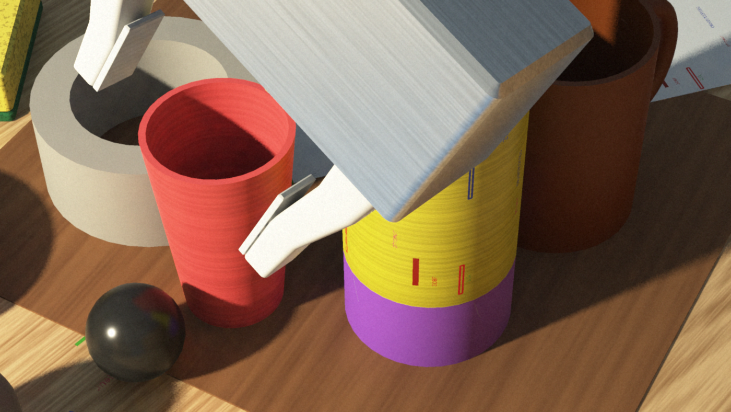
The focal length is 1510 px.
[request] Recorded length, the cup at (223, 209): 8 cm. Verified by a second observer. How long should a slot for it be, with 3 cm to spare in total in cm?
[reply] 11 cm
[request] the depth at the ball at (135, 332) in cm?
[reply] Around 45 cm
